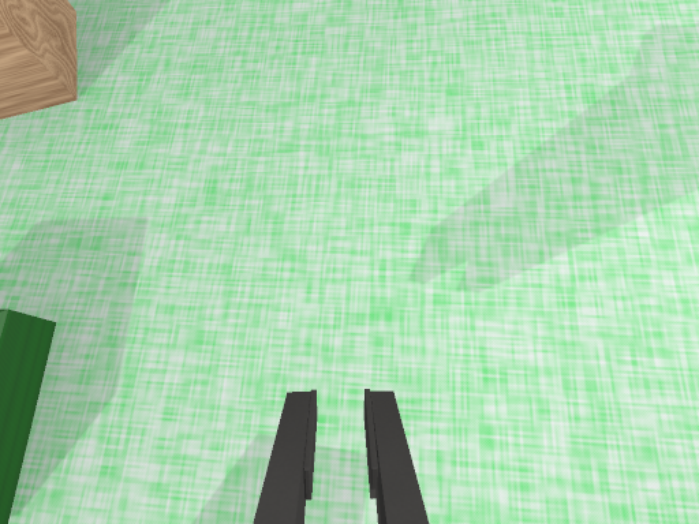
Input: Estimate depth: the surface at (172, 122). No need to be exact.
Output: 19 cm
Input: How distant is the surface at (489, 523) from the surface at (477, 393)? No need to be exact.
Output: 4 cm
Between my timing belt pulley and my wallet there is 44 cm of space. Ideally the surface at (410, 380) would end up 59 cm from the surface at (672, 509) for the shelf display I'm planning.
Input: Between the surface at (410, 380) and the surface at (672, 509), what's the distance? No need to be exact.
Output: 8 cm
